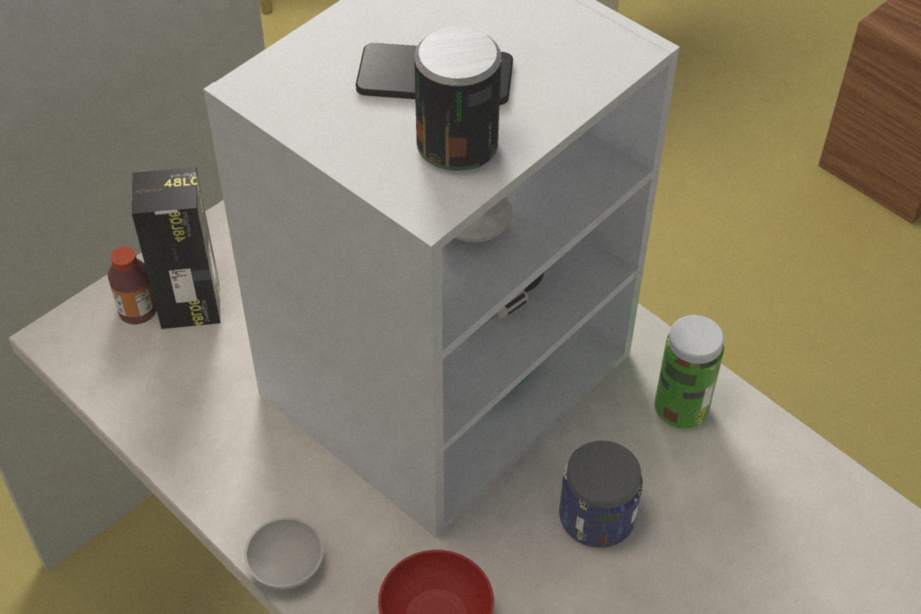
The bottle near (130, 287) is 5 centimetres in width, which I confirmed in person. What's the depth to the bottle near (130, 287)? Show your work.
Actual size = 5.0 cm (as stated)
Opposite edges: (111, 290), (148, 280)
Size in the image = √((148 - 111)² + (290 - 280)²) = 38 px
Focal length ≈ 1410 px
Distance = focal length · actual size / size in the image = 1410 · 5.0 / 38 = 185.5 cm
